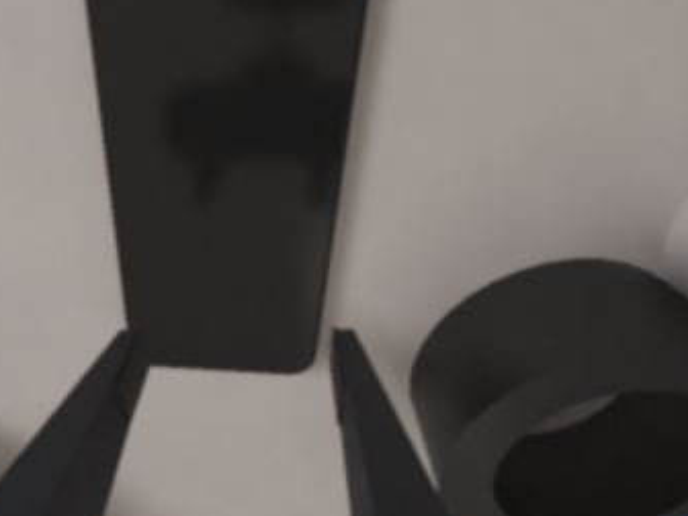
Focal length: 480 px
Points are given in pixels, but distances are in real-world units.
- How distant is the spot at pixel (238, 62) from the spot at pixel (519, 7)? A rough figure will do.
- 0.08 m.
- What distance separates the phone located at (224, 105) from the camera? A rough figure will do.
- 0.14 m.
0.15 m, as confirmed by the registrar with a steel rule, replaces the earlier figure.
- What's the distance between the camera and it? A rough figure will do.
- 0.15 m.
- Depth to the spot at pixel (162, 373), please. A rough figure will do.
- 0.21 m.
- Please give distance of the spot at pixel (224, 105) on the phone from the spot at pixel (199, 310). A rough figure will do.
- 0.08 m.
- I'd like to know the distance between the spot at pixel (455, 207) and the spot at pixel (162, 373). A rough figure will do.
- 0.15 m.
